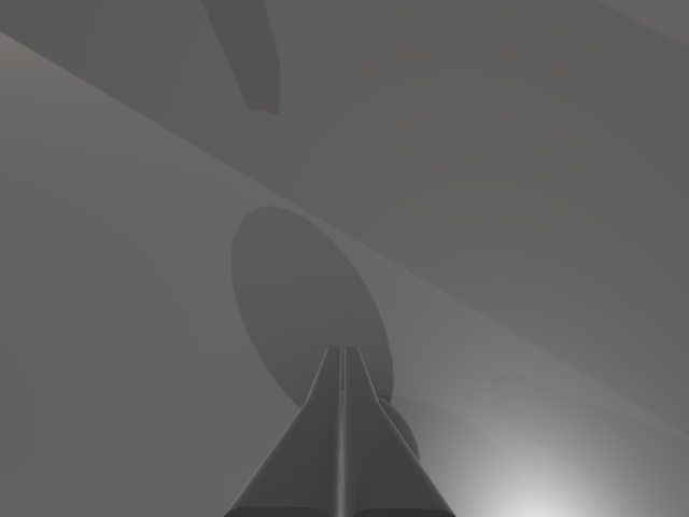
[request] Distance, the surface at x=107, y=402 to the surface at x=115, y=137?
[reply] 9.9 cm
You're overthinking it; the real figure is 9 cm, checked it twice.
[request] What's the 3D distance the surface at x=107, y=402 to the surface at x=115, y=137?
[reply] 9 cm
